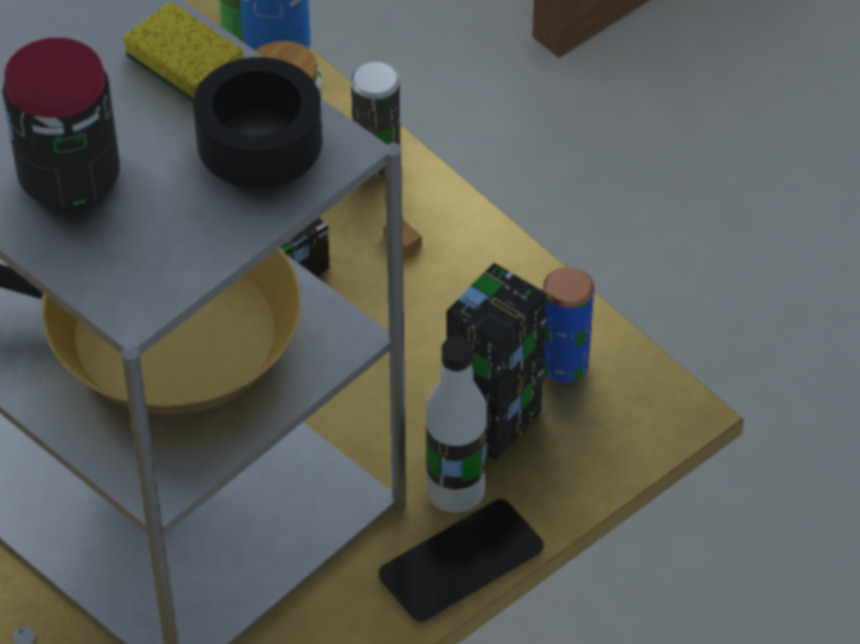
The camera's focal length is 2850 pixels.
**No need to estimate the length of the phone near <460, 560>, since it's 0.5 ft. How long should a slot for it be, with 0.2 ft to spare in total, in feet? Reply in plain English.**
Going by the figure you gave, it's 0.7 ft.

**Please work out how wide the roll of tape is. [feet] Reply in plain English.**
0.3 ft

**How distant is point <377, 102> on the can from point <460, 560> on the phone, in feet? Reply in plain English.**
It comes to 1.7 ft.

